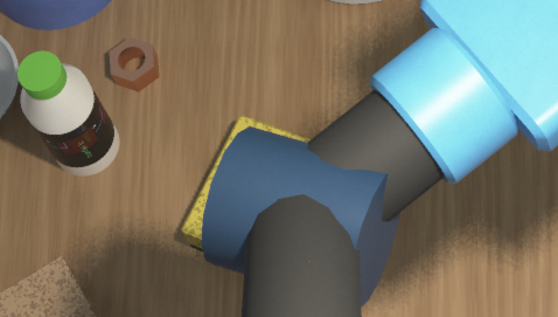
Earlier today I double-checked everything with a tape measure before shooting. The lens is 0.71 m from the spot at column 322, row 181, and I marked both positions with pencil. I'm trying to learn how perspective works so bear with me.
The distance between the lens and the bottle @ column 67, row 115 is 0.96 m.
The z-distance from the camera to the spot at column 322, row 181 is 0.71 m.
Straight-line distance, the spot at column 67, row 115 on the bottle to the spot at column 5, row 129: 0.092 m.
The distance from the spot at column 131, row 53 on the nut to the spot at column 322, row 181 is 0.35 m.
